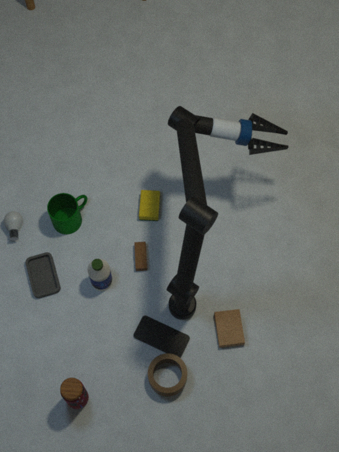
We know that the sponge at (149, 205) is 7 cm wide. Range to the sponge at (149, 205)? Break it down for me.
Real size = 7.0 cm (given)
Opposite edges: (139, 204), (158, 206)
Apparent size = √((158 - 139)² + (206 - 204)²) = 19 px
Focal length ≈ 740 px
Distance = focal length × real size / apparent size = 740 × 7.0 / 19 = 272.6 cm
